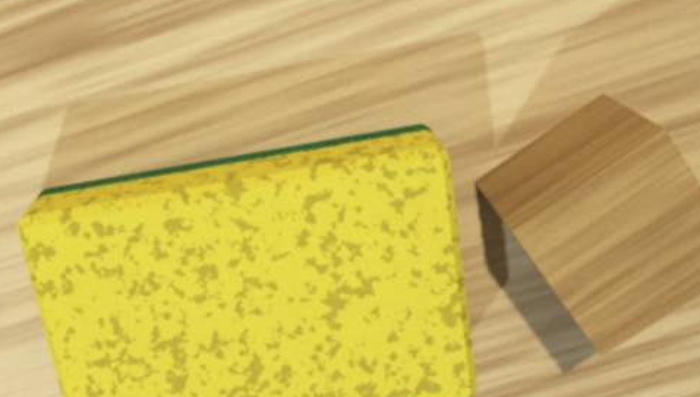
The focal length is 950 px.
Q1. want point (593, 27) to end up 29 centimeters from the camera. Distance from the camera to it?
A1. 23.8 centimeters.

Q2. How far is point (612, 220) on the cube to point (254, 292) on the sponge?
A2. 8.2 centimeters.

